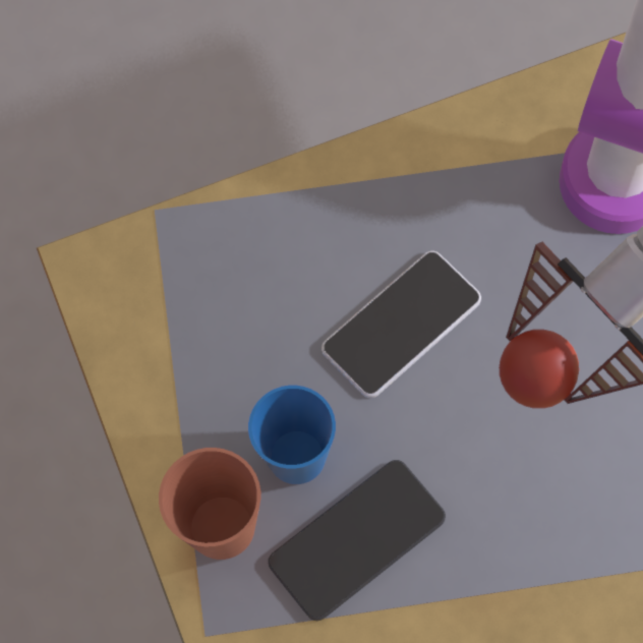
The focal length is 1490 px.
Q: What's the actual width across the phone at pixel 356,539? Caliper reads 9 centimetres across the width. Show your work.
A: Physical size = 9.0 cm (given)
Answer: 9.0 cm
